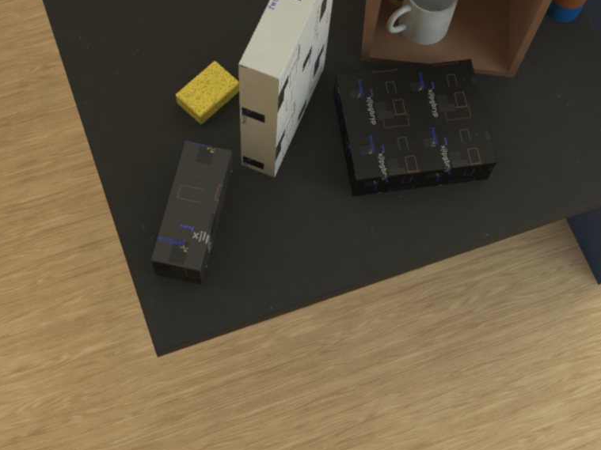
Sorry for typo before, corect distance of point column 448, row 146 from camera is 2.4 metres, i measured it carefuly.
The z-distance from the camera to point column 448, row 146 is 2.4 metres.
